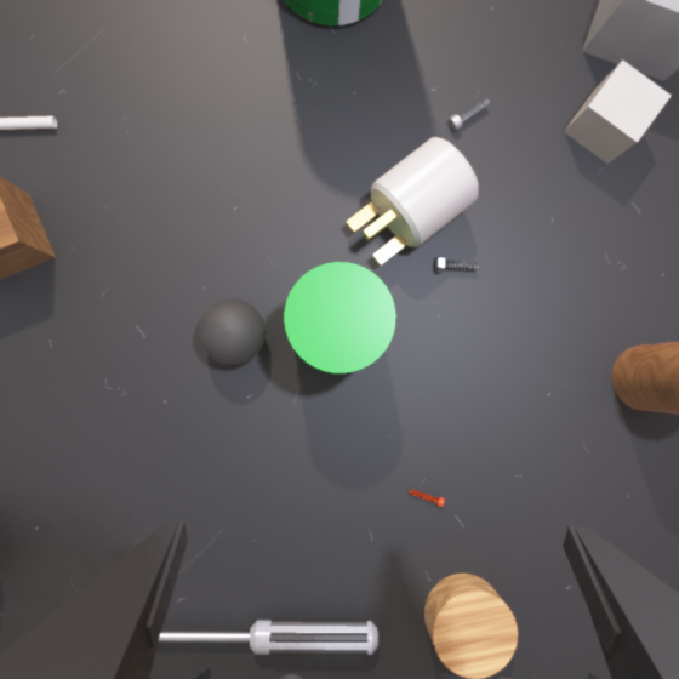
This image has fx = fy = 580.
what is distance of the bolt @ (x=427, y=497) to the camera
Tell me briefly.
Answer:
Depth: 29.9 cm.
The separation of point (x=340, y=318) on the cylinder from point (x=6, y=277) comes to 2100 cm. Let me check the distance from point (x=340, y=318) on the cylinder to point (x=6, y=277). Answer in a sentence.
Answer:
2100 cm can't be right. It looks like about 18.7 cm.
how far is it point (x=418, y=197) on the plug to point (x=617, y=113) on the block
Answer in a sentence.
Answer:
It comes to 11.2 cm.
